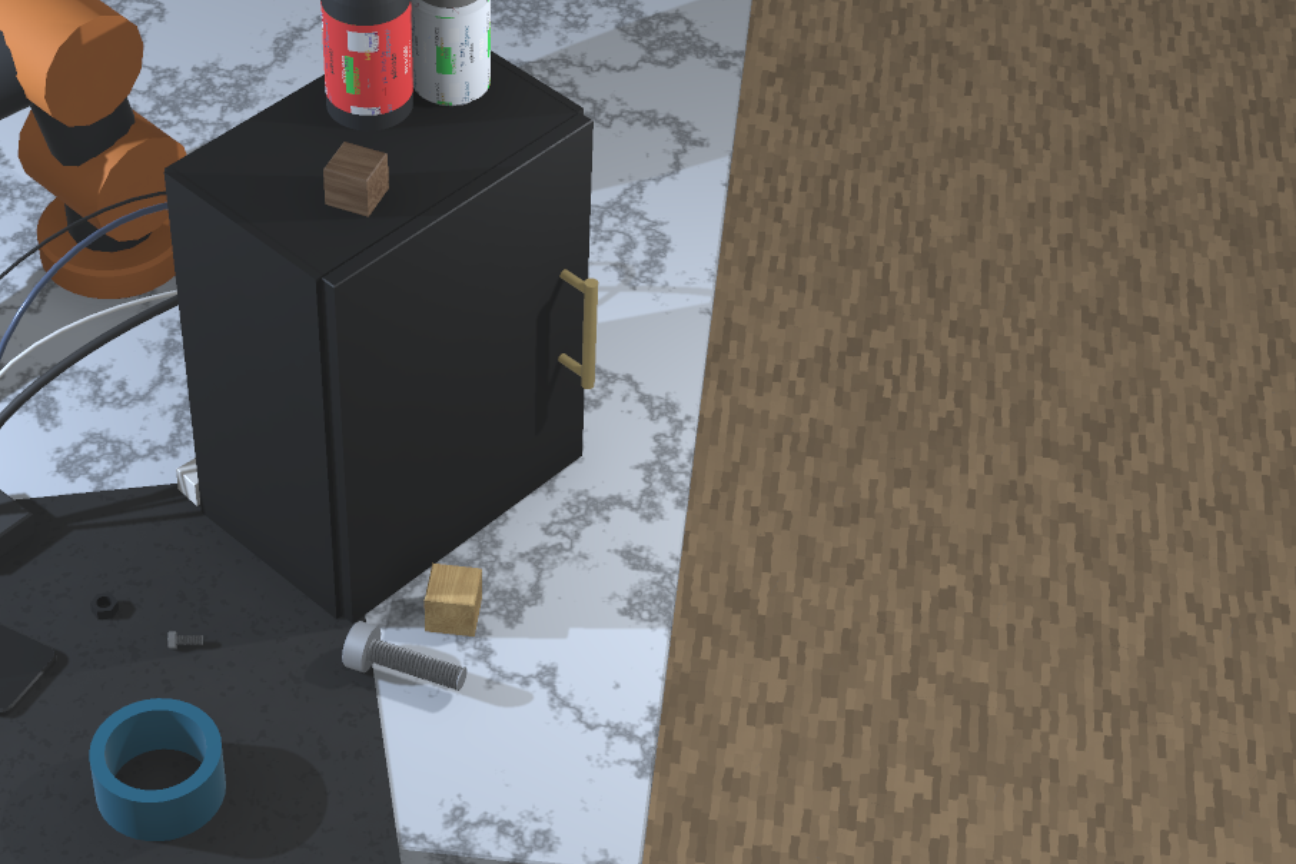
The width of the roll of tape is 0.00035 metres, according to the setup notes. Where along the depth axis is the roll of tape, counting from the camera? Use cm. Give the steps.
0.00035 metres can't be right, so I'll go by the picture.
Real size ≈ 9.6 cm
Edges: (93, 777), (222, 762)
Size in pixels = sqrt((222 - 93)^2 + (777 - 762)^2) = 130 px
Focal length ≈ 2760 px
Depth = focal length * real size / size in pixels = 2760 * 9.6 / 130 = 203.8 cm
